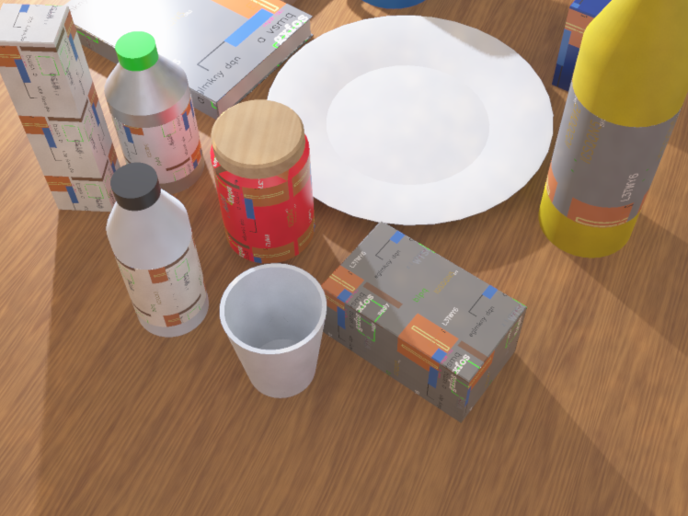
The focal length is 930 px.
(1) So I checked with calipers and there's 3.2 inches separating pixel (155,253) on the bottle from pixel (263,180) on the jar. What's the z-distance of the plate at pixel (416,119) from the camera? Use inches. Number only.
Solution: 28
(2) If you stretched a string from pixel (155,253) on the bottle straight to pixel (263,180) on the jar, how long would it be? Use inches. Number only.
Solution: 3.2
